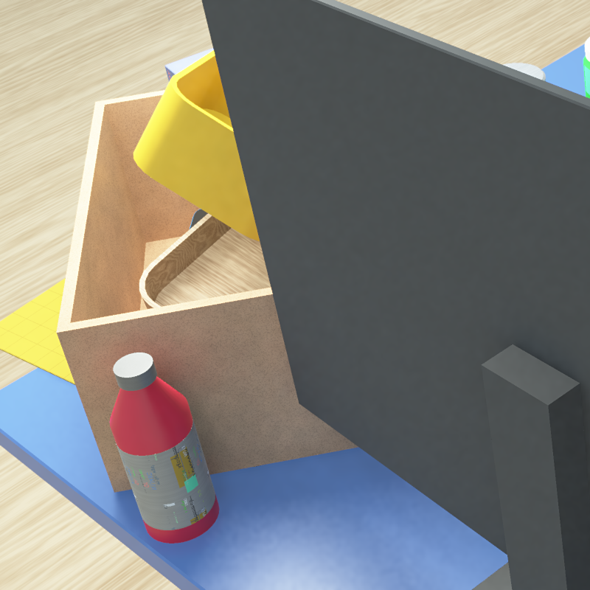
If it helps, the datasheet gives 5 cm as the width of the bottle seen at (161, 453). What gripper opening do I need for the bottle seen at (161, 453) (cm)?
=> 5 cm
